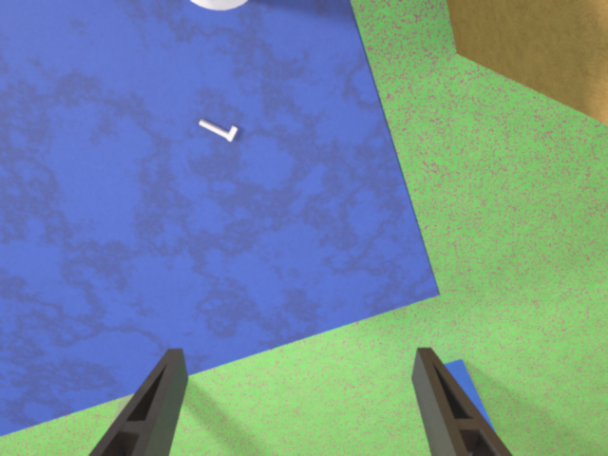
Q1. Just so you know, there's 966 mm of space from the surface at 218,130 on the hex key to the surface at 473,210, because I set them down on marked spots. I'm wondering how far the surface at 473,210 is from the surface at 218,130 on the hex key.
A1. 966 mm

